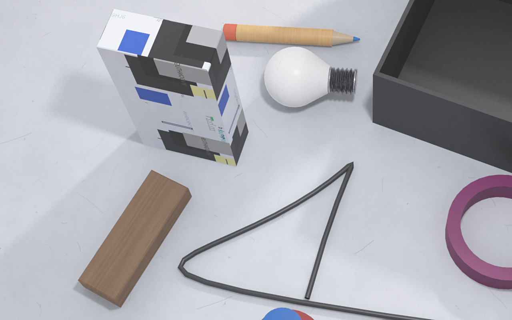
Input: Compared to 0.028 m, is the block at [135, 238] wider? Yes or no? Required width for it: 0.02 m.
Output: Yes.
